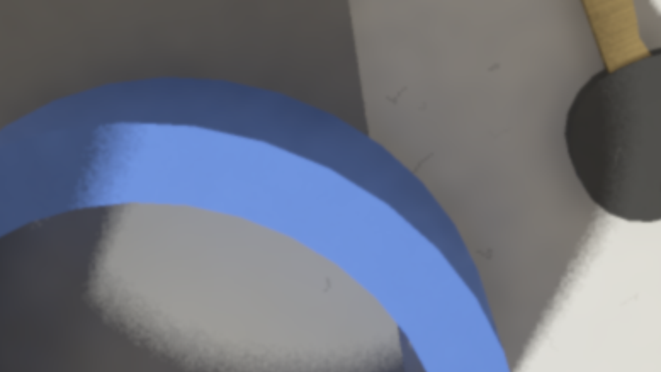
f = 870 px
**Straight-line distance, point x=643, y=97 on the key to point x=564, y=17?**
Approx. 1.6 cm

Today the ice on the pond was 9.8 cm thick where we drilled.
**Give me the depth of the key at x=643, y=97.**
Approx. 12.1 cm

